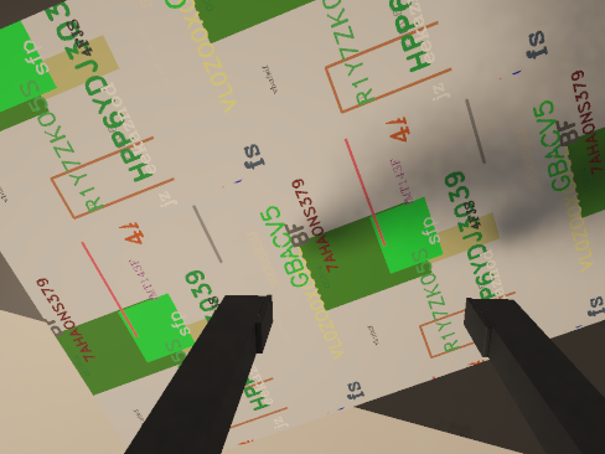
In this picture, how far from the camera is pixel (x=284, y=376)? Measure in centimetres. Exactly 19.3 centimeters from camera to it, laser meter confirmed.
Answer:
19.3
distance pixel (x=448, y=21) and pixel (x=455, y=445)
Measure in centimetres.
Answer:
19.9
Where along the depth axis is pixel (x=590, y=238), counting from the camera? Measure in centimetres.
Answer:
16.6
